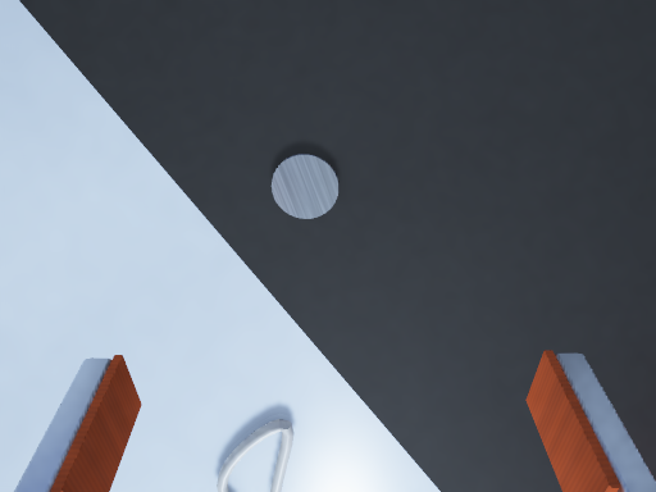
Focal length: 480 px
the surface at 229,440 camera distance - 23.5 centimeters
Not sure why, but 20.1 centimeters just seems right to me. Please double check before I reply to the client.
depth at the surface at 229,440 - 23.5 centimeters
